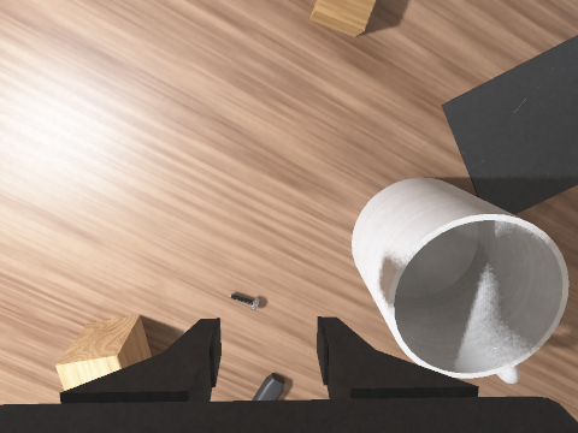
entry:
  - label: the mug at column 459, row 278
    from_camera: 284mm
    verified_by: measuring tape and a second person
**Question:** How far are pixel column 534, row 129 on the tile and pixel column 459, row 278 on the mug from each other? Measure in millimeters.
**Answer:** 100mm

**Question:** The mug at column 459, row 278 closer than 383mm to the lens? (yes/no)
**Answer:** Yes

